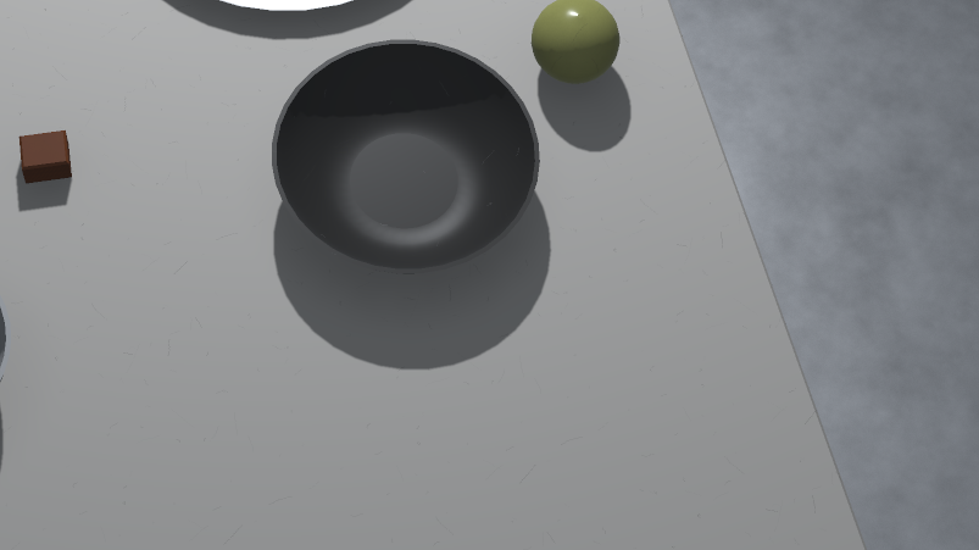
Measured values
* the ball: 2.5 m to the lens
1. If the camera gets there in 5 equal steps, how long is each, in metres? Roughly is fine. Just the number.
0.5
